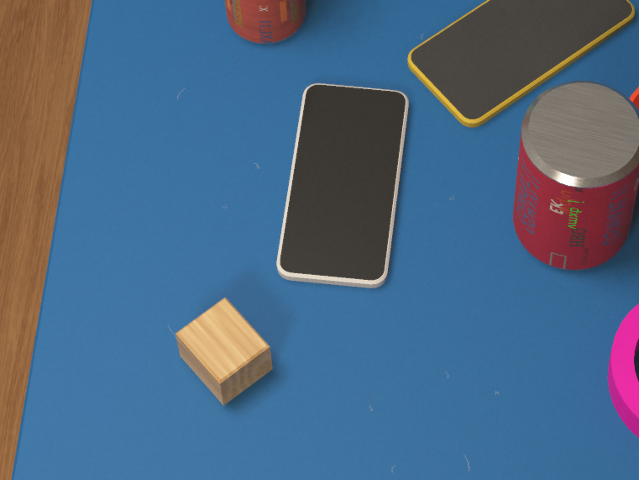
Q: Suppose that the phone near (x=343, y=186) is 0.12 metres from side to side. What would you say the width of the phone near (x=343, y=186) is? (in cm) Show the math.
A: Physical span ~ 12.0 cm (as stated)
No estimate is needed, so the answer is 12.0 cm.
